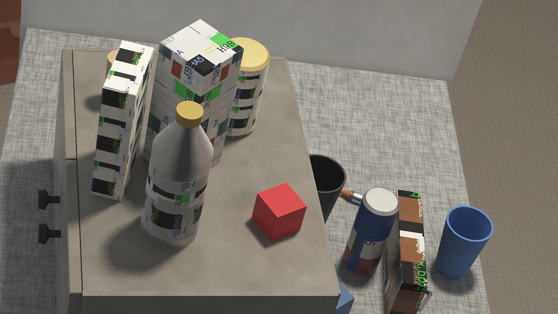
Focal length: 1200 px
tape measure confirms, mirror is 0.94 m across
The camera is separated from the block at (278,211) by 1.43 m.
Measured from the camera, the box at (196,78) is 1.38 m away.
